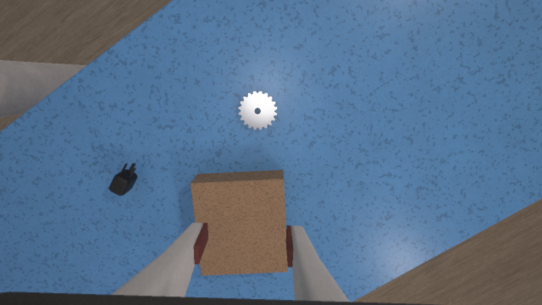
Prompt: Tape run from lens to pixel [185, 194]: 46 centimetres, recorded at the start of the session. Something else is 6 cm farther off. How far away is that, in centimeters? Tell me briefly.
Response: That comes to 52 cm.

